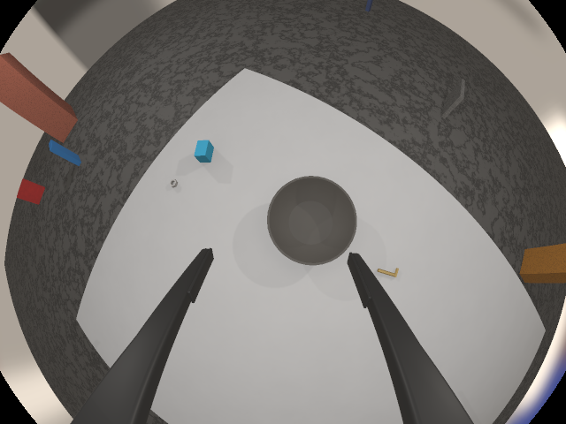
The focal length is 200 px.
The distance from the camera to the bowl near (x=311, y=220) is 29.1 centimeters.
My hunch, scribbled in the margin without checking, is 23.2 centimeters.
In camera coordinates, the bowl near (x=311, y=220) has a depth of 29.1 centimeters.
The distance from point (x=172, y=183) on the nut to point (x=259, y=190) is 16 centimeters.
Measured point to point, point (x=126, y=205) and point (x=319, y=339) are 42.3 centimeters apart.
